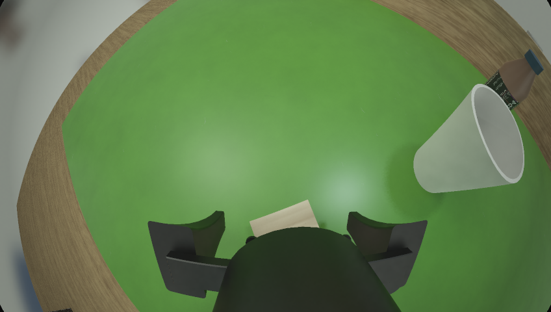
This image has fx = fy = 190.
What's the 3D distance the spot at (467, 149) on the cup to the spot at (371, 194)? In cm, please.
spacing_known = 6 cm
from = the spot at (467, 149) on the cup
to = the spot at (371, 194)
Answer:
6 centimeters.
